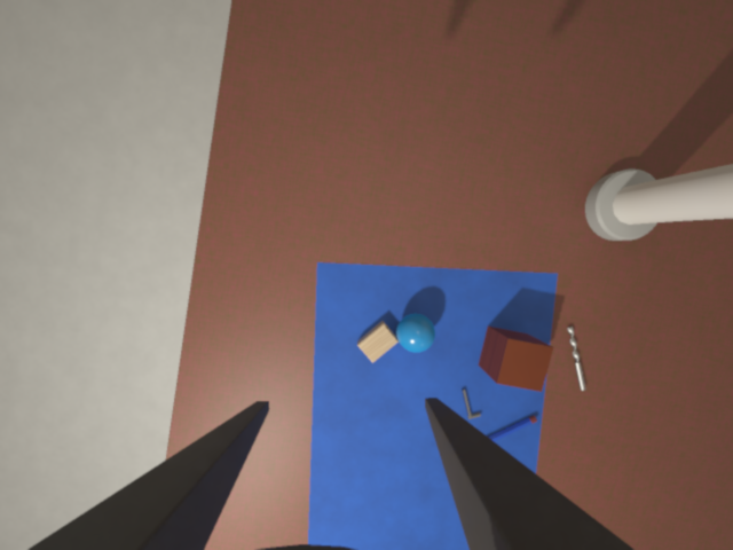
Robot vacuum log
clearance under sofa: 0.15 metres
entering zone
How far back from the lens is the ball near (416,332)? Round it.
0.36 metres
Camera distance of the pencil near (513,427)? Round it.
0.42 metres
